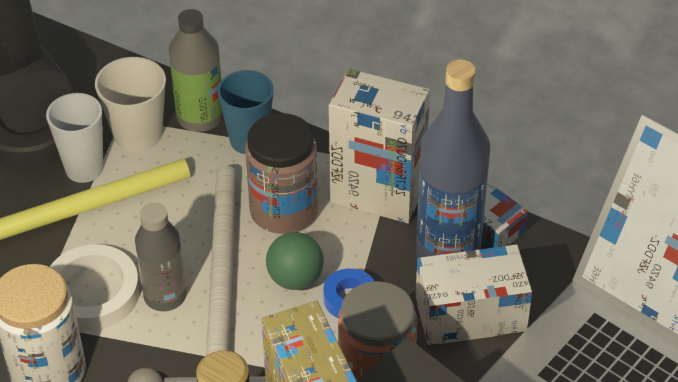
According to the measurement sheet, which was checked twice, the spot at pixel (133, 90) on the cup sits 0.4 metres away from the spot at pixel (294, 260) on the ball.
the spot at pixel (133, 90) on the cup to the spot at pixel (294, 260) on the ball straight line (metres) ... 0.4
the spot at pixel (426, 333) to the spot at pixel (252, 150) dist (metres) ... 0.3
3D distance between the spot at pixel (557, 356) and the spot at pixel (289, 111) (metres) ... 1.8
